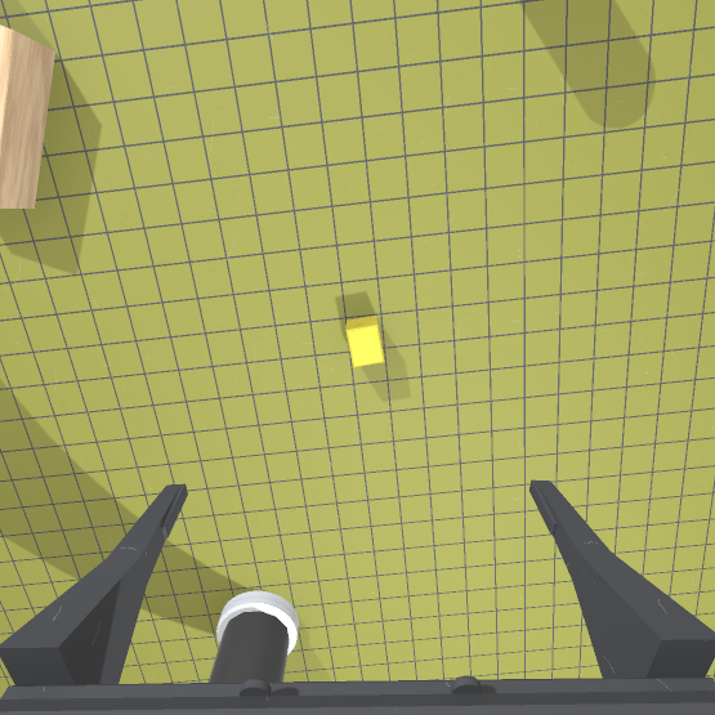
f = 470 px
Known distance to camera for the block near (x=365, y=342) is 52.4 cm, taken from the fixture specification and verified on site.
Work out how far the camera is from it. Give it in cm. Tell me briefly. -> Using the given value, 52.4 cm.
